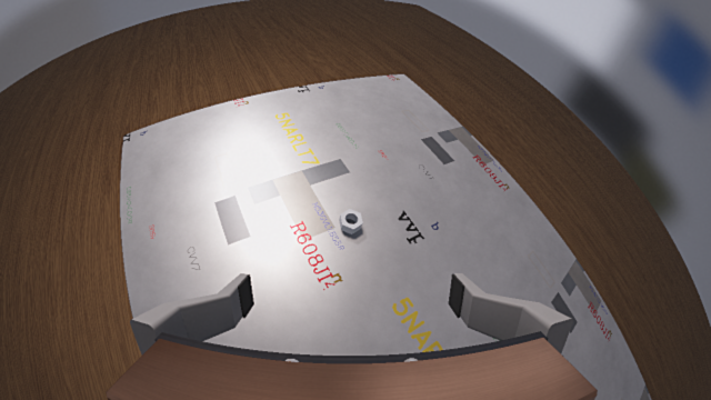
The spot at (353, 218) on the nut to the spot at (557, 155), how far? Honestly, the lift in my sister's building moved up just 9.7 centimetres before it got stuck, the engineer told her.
approx. 268.8 centimetres
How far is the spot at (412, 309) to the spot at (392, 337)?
approx. 4.1 centimetres
